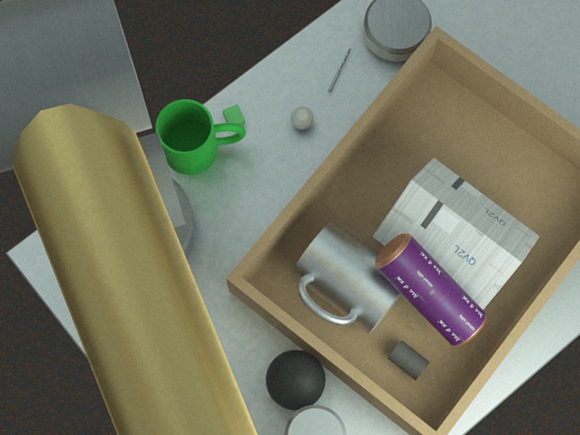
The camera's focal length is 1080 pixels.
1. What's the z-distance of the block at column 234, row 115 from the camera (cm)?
133.9 cm or so.
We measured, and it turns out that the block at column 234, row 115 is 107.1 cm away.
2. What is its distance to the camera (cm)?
From what you told me, 107.1 cm.
